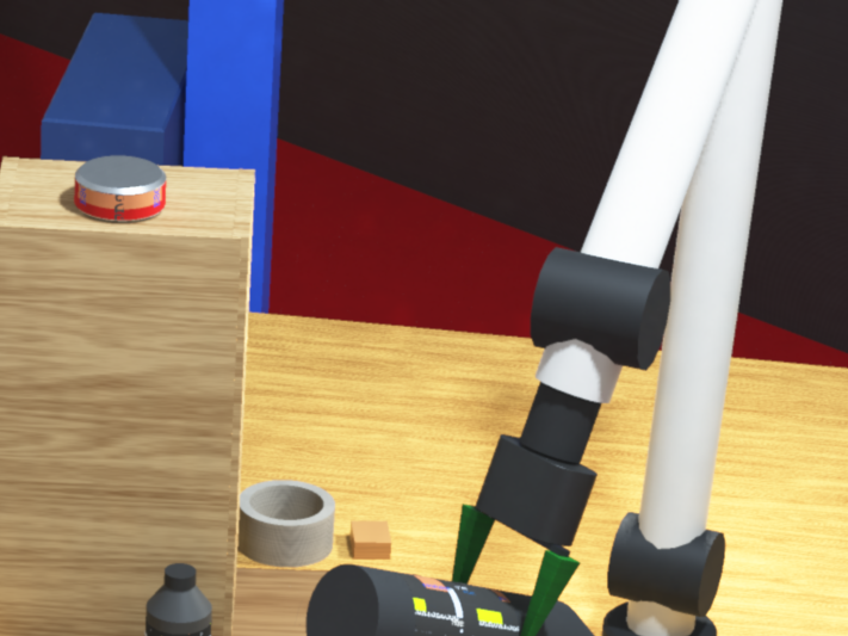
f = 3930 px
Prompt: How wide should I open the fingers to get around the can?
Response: About 0.08 metres.

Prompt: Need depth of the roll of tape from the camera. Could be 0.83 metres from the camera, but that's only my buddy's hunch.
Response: About 3.94 metres.

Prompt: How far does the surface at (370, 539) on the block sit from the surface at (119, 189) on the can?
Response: About 0.56 metres.

